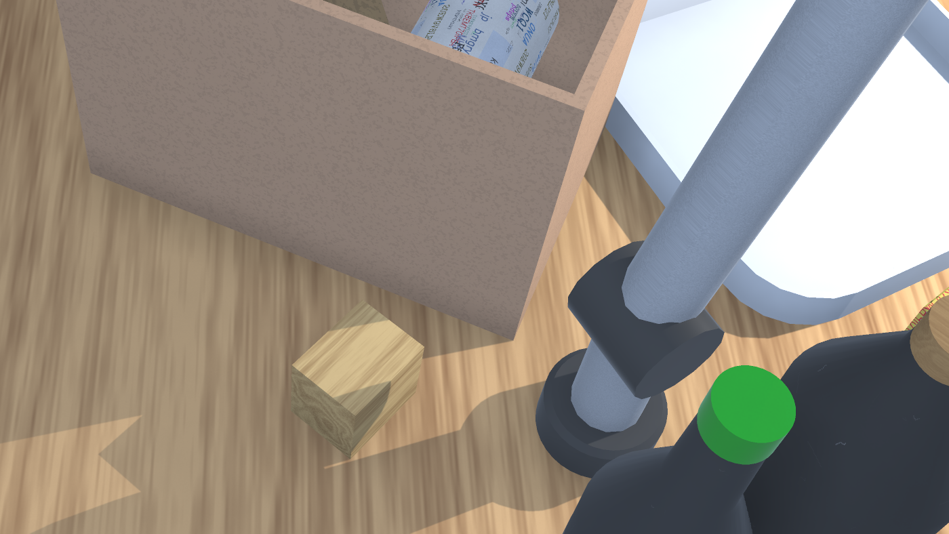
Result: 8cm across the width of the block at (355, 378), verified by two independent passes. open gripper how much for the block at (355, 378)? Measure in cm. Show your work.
Physical size = 8.0 cm (as stated)
Answer: 8.0 cm
